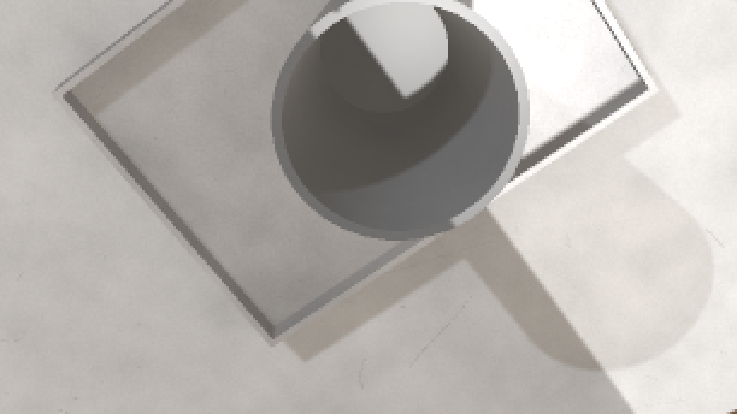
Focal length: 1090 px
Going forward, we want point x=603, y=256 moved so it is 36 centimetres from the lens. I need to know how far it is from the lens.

41.4 centimetres

